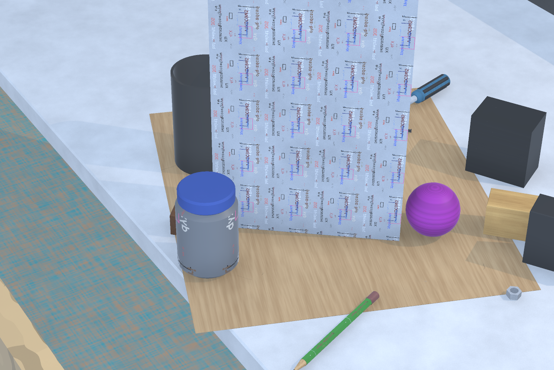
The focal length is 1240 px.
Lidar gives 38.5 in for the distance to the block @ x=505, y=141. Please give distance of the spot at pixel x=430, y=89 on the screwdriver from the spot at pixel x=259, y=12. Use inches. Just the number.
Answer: 11.8
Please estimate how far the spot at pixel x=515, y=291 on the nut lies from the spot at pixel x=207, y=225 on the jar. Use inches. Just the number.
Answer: 8.9
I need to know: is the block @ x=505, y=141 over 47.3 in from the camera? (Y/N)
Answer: N.
